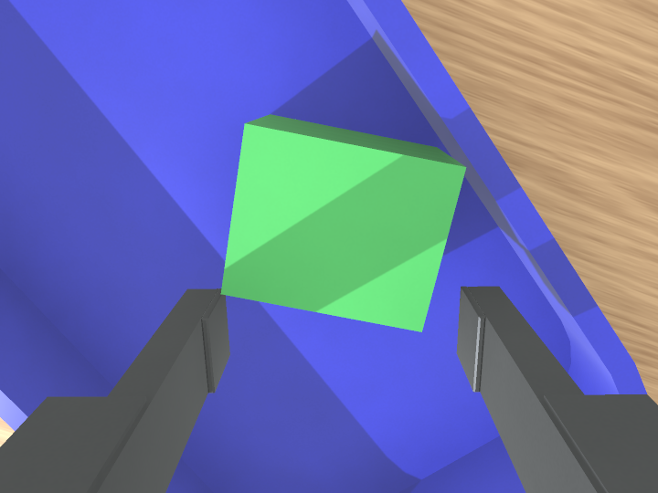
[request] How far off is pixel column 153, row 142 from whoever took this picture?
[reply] 7.4 inches
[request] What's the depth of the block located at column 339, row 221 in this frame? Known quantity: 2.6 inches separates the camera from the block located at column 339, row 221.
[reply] 2.6 inches
